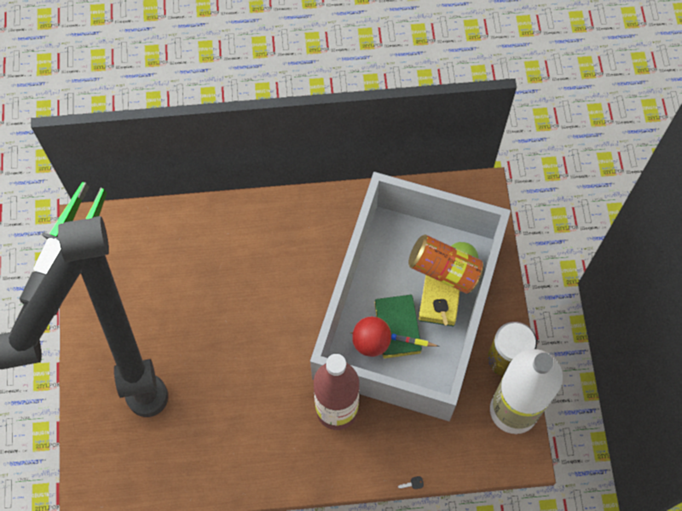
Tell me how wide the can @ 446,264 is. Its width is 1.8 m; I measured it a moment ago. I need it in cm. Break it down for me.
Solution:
1.8 m can't be right, so I'll go by the picture.
Distance from the camera ≈ 194.7 cm
Edge pixels: (438, 280), (453, 248)
Size in the image = √((453 − 438)² + (280 − 248)²) = 35 px
Focal length ≈ 1100 px
Real size = distance from the camera × size in the image ÷ focal length = 194.7 × 35 ÷ 1100 = 6.2 cm
